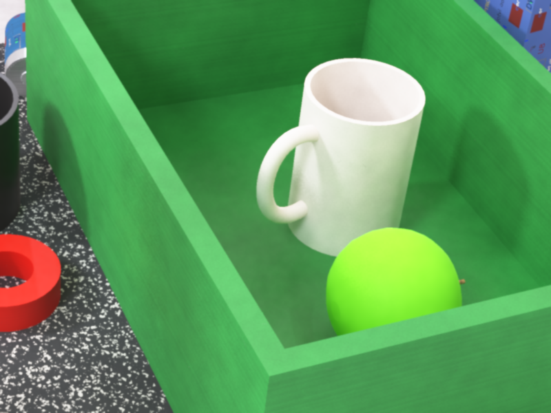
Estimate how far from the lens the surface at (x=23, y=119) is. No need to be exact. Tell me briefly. The camera is 88 cm from the surface at (x=23, y=119).
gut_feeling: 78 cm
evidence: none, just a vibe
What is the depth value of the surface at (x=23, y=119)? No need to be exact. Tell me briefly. Estimated at 88 cm.
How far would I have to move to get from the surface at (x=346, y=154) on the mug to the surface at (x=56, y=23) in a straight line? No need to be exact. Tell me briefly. Looks like 19 cm.
